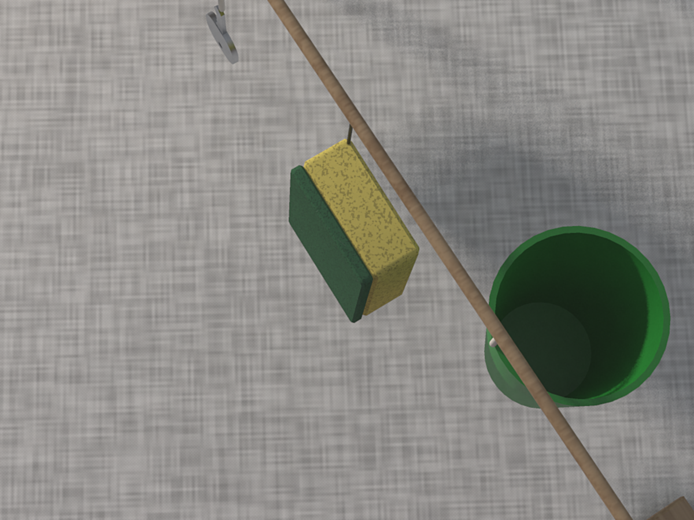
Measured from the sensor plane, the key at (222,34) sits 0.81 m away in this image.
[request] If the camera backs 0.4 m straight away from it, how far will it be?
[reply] That would be 1.21 m.
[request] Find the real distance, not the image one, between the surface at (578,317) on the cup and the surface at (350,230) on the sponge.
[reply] 0.137 m
